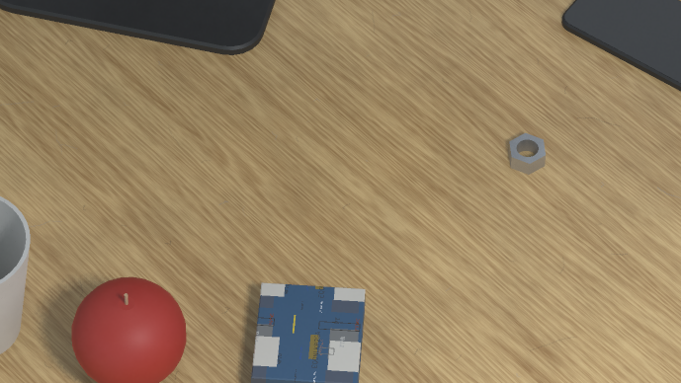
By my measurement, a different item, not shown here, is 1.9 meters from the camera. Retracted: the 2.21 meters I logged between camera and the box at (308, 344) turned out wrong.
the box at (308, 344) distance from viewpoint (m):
2.29
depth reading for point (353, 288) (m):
2.32
